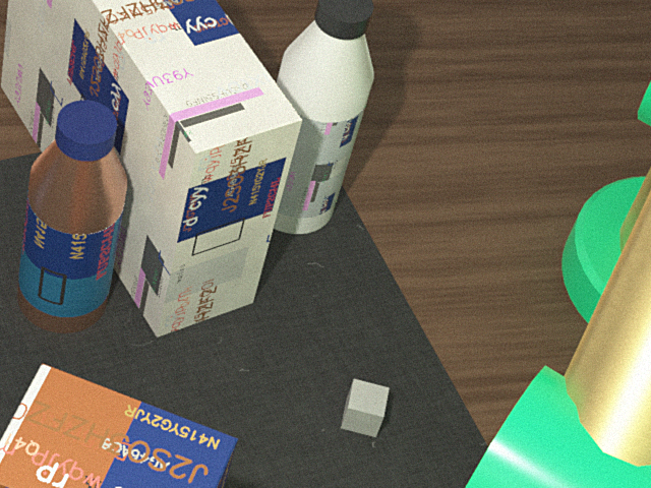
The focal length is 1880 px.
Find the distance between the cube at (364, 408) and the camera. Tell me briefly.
102.5 cm, roughly.
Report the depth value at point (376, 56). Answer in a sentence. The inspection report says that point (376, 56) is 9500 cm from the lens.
Roughly 122.9 cm. The 9500 cm figure must have the wrong number or unit.
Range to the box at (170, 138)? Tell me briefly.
Somewhere near 95.4 cm.
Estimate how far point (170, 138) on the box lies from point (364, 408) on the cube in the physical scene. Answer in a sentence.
It comes to 18.8 cm.
